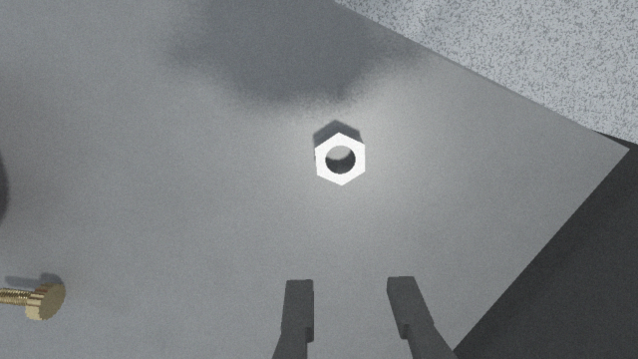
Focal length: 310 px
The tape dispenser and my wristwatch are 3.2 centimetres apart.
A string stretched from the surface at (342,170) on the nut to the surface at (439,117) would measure 7.5 centimetres.
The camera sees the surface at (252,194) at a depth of 23.3 centimetres.
